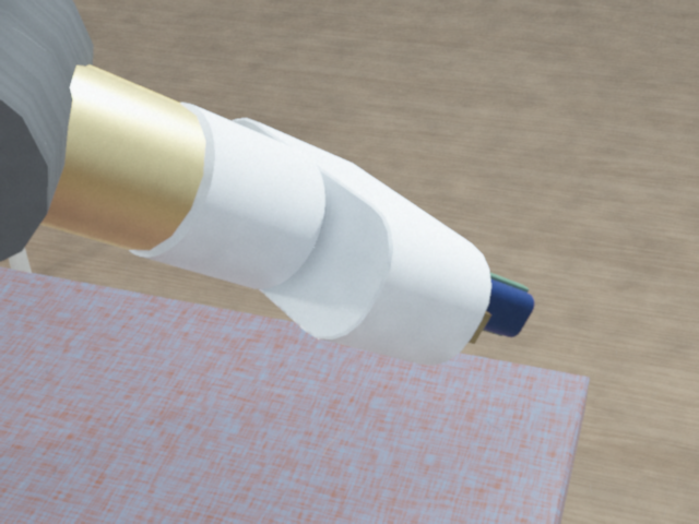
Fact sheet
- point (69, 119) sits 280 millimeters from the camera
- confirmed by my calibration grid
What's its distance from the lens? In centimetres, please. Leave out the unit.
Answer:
28
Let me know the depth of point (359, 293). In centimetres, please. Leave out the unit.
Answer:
33.3
